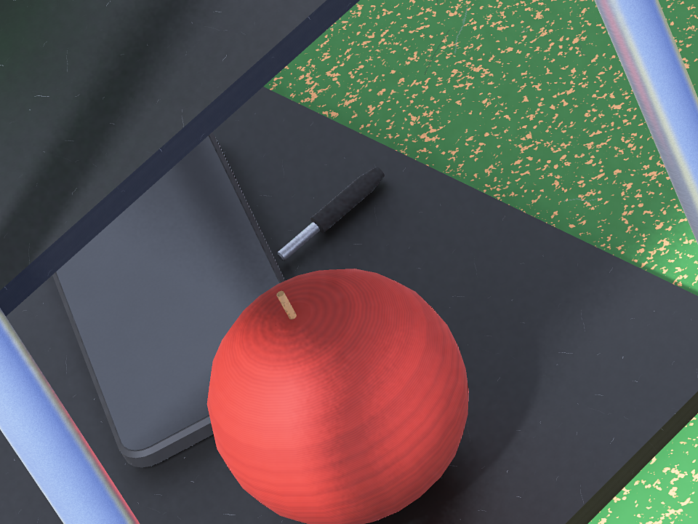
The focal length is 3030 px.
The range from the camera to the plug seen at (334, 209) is 107.4 centimeters.
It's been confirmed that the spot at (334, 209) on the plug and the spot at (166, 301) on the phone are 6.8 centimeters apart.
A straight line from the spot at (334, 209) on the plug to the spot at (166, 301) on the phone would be 6.8 centimeters long.
